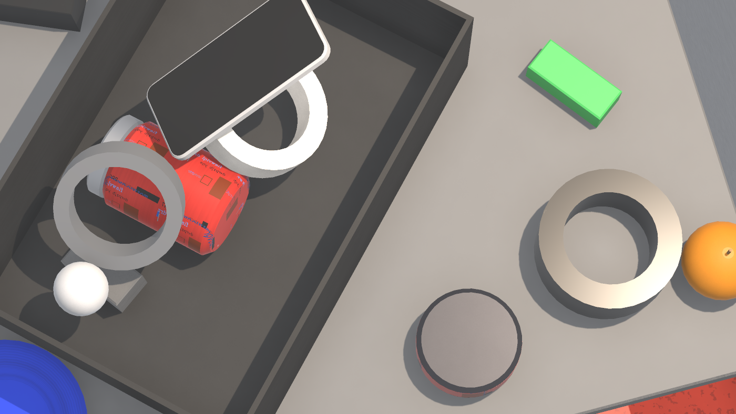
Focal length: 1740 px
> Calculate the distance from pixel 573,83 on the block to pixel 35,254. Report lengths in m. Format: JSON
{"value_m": 0.47}
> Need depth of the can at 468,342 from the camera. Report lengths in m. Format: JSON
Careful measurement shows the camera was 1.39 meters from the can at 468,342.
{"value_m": 1.39}
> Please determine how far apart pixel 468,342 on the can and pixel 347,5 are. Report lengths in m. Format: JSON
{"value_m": 0.31}
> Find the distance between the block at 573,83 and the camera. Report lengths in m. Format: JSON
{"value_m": 1.45}
